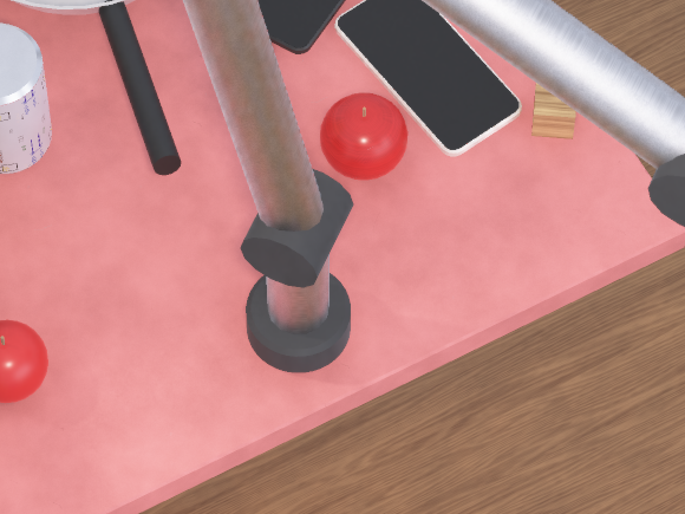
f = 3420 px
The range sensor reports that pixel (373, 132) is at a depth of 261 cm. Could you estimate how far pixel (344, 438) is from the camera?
360 cm
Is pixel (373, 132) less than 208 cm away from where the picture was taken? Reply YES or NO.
NO
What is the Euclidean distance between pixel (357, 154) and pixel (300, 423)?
21 cm
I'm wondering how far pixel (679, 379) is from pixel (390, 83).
103 cm
